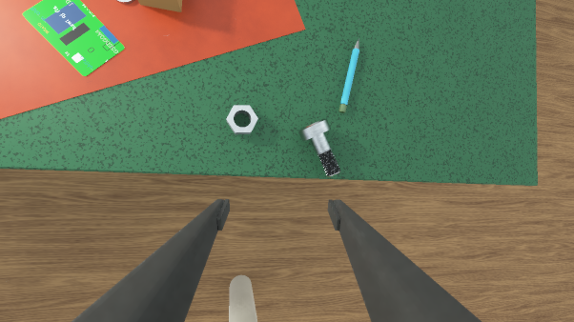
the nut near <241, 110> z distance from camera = 11 inches
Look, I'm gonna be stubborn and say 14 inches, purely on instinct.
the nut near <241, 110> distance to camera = 11 inches
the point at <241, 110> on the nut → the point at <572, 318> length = 89.1 inches
